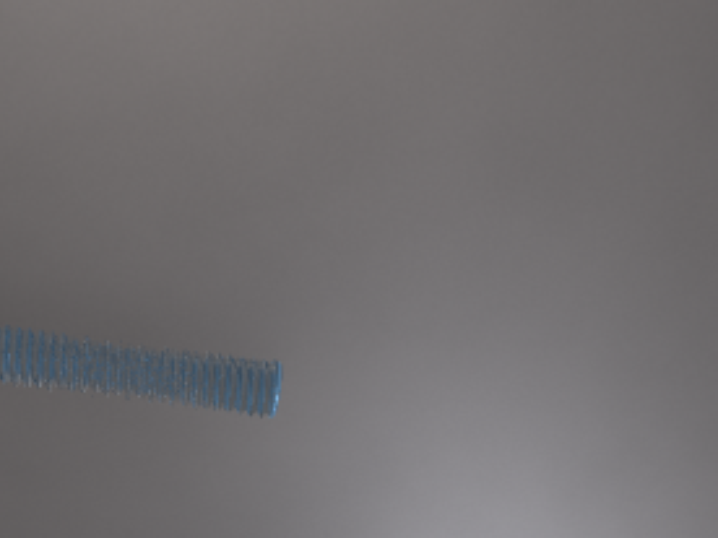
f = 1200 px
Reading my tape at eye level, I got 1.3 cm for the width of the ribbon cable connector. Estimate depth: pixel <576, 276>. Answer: 19.8 cm
